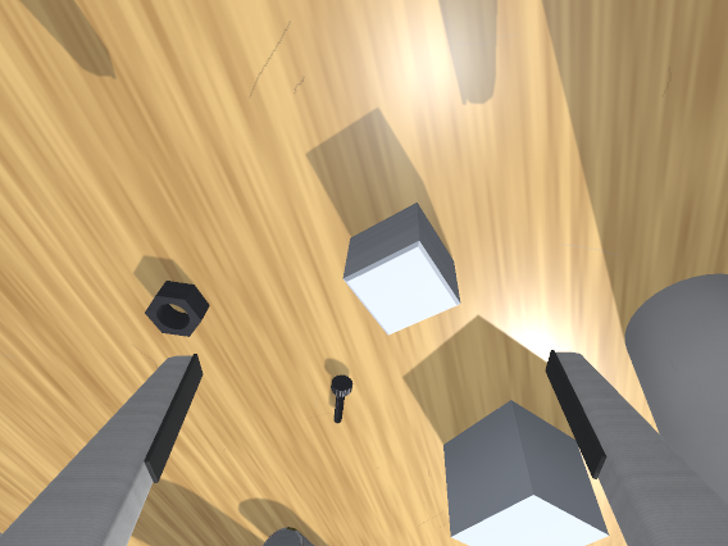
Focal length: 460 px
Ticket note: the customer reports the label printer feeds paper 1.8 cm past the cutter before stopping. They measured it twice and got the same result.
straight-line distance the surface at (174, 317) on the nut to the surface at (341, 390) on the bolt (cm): 7.6
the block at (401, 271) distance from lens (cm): 14.1
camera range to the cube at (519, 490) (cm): 18
